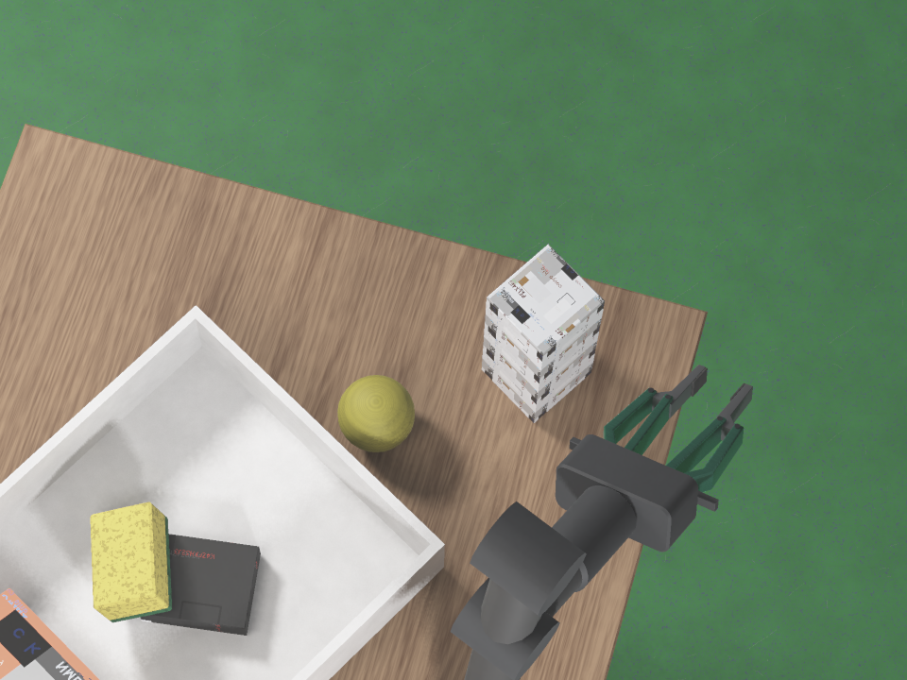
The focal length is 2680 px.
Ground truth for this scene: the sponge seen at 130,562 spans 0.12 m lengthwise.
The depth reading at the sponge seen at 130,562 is 2.87 m.
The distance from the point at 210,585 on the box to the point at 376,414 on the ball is 0.26 m.
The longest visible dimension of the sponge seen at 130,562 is 0.12 m.
